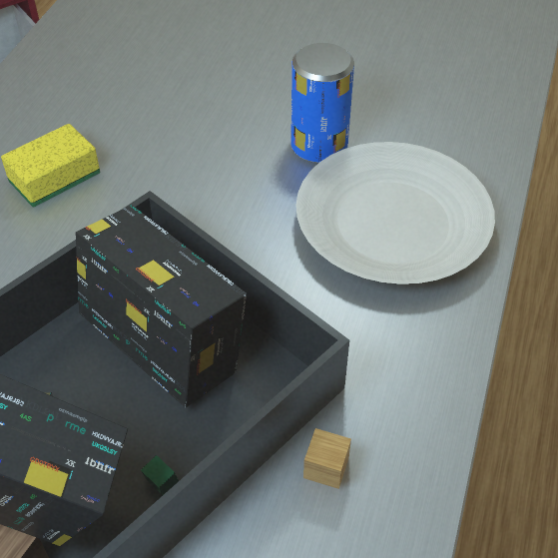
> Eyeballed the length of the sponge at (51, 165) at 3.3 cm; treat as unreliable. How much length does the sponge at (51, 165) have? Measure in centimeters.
Along its longest axis, the sponge at (51, 165) measures 9.5 cm.
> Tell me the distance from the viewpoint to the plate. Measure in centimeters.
The plate sits 94.1 cm from the camera.
